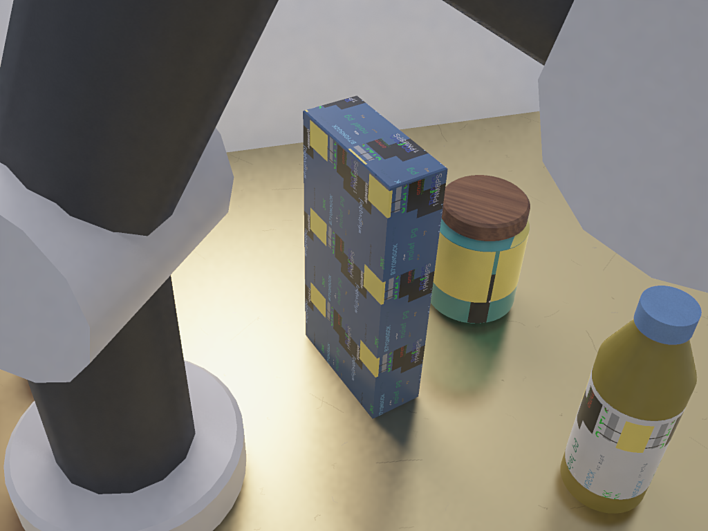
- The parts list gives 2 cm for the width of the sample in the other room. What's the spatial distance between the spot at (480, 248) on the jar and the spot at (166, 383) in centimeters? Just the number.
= 23.9
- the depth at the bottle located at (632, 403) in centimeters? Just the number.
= 42.1
